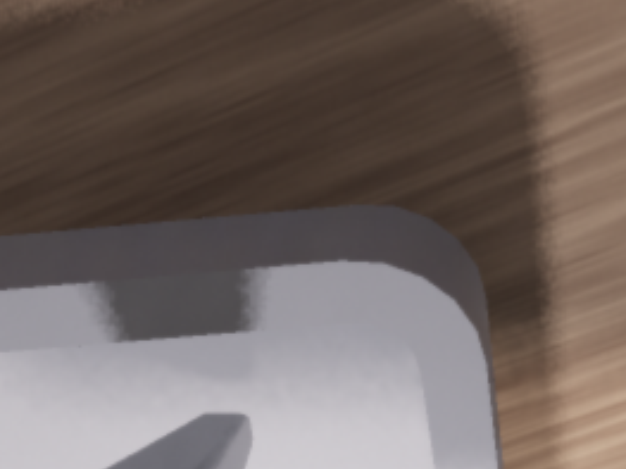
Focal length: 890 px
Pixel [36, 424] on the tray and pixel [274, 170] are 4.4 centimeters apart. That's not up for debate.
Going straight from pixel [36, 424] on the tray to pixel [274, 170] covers 4.4 centimeters.
